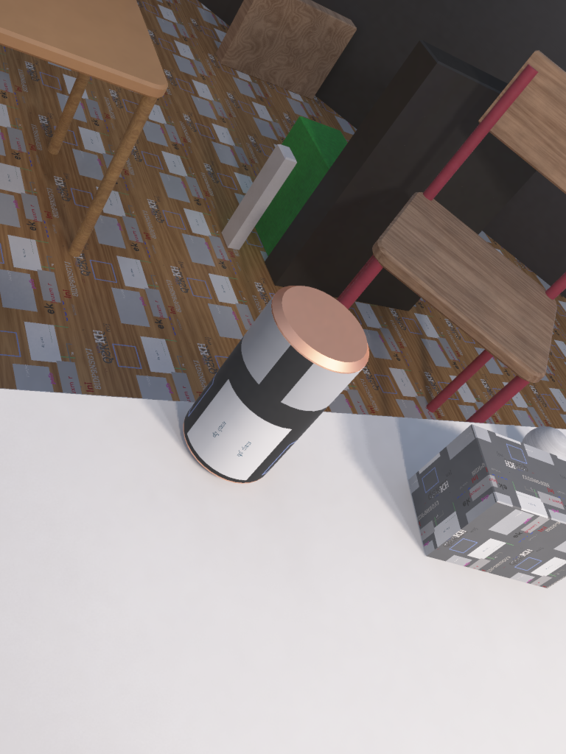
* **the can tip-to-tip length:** 0.133 m
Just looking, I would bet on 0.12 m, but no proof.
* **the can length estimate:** 0.133 m
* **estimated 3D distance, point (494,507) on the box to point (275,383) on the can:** 0.181 m
